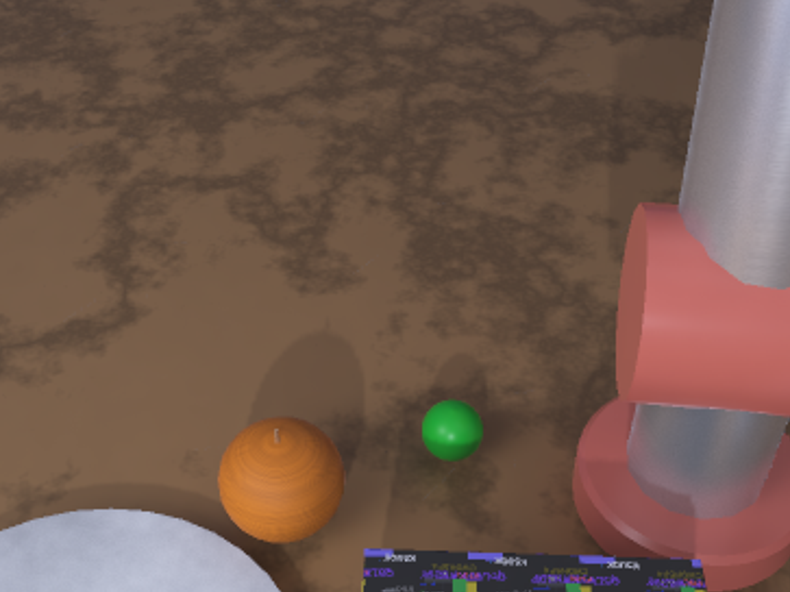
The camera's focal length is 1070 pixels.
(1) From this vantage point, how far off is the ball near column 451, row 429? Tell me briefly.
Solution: Roughly 0.676 m from the viewpoint.
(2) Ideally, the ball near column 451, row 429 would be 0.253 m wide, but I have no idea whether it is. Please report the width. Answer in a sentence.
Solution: It's about 0.037 m across.
